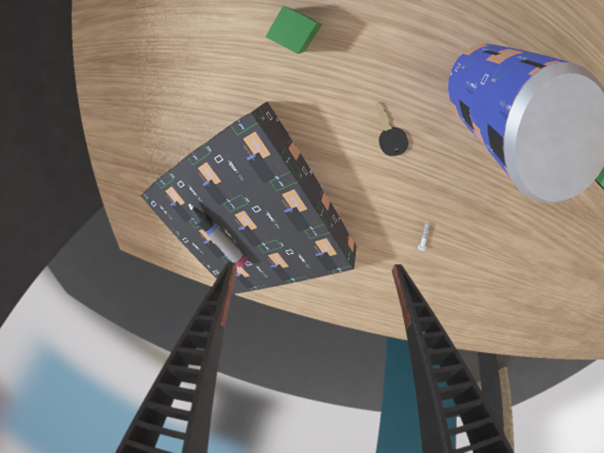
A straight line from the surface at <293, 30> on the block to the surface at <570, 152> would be 17.7 cm long.
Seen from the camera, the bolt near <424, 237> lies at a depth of 25.9 cm.
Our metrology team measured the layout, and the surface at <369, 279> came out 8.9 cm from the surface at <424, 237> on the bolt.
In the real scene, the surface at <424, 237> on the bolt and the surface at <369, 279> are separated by 8.9 cm, point to point.
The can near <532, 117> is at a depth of 7.4 cm.
